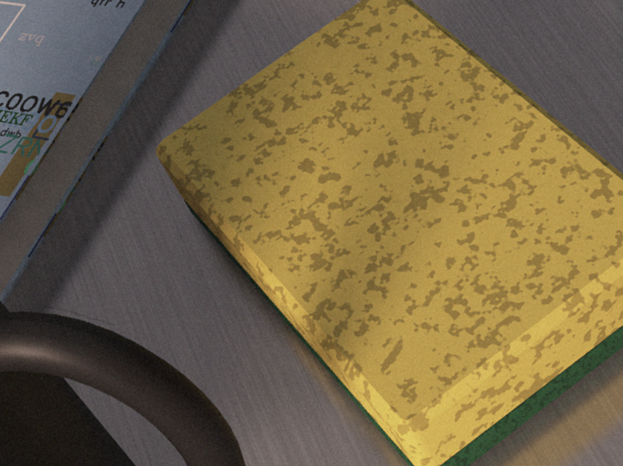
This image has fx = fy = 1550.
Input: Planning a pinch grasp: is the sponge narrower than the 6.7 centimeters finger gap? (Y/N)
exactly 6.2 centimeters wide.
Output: Y
